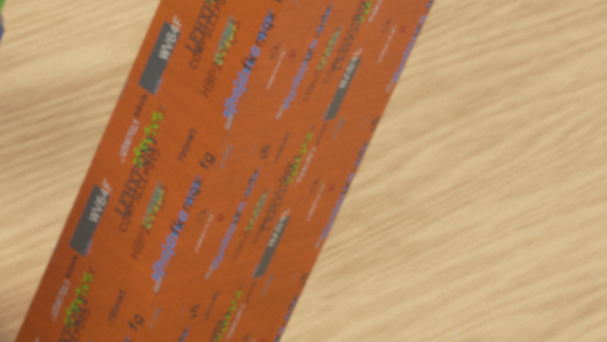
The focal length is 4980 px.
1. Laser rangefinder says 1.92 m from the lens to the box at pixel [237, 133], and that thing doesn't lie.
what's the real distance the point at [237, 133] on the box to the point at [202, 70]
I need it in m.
0.03 m.
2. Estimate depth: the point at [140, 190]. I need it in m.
1.94 m.
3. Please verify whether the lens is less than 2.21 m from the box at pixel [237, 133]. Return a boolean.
True
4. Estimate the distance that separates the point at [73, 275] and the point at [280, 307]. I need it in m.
0.11 m.
